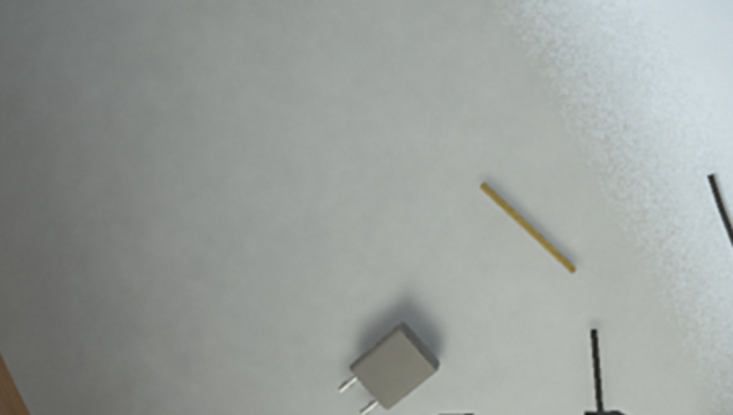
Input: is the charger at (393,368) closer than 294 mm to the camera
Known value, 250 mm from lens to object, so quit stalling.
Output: Yep
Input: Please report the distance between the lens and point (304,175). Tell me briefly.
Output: It's 272 mm away.
